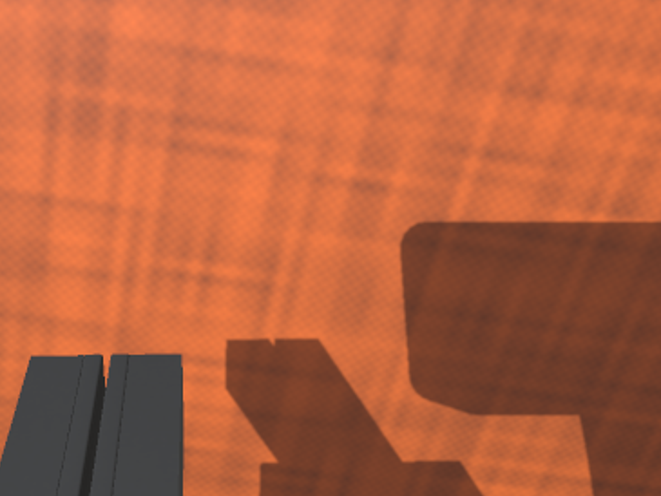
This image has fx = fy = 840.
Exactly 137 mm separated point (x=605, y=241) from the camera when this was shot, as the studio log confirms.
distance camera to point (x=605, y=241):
137 mm
